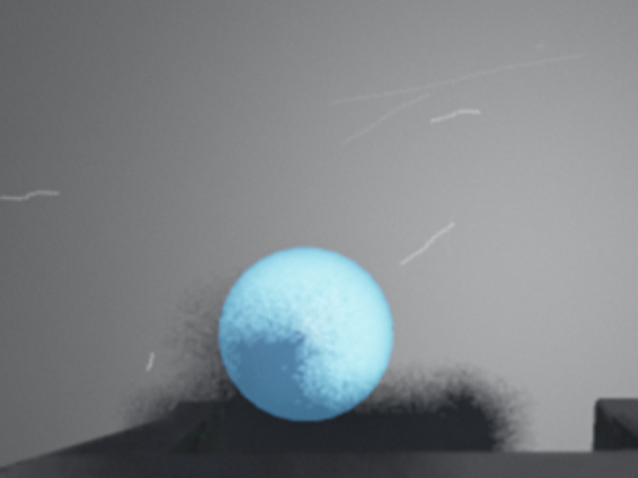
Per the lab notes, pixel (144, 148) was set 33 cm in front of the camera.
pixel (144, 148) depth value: 33 cm
